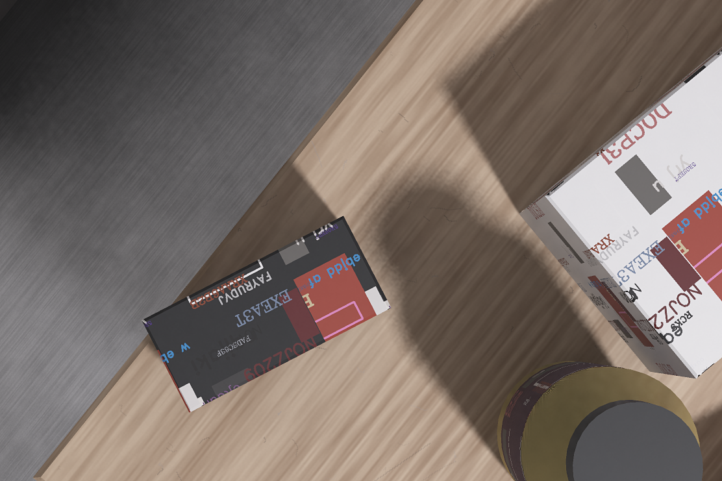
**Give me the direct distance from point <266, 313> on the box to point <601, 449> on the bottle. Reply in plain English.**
Just about 109 mm.

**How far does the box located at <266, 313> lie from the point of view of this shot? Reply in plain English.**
That's 465 mm.

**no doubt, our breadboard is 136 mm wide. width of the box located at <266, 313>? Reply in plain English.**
Around 28 mm, I'd say.

